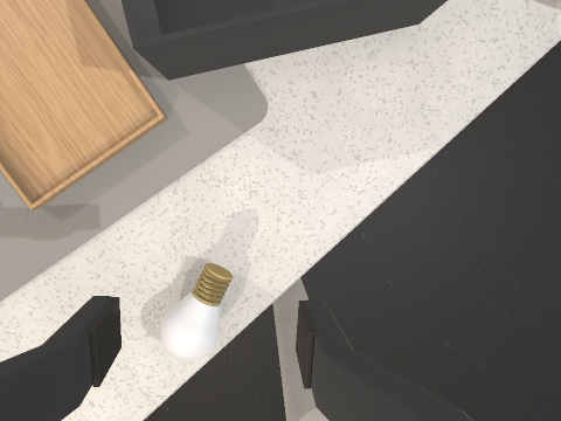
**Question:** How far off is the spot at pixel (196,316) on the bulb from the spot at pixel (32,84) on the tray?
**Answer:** About 22.9 cm, straight-line.

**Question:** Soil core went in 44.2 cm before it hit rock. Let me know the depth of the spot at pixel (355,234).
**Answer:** Roughly 129.9 cm.

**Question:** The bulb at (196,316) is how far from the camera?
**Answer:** I'd say 29.1 cm.

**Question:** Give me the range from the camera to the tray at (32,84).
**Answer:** The camera is 29.4 cm from the tray at (32,84).

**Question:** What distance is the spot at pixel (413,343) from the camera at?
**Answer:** Somewhere near 136.7 cm.

